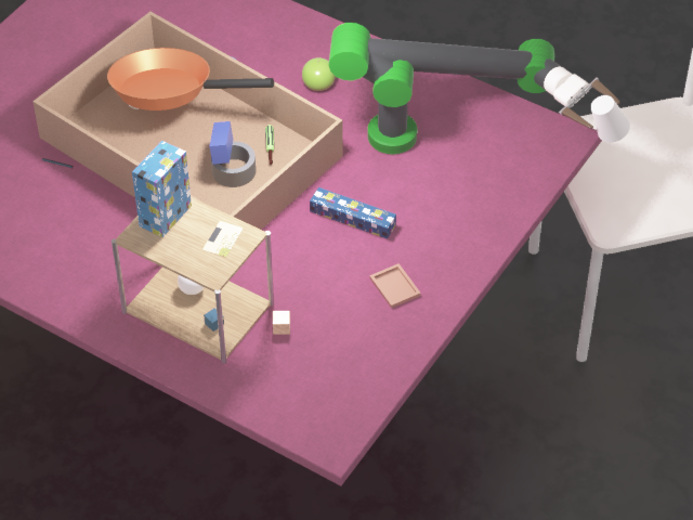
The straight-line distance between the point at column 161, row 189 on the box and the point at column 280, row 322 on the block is 1.4 ft.
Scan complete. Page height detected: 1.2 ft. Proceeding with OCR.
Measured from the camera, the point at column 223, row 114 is 14.1 ft away.
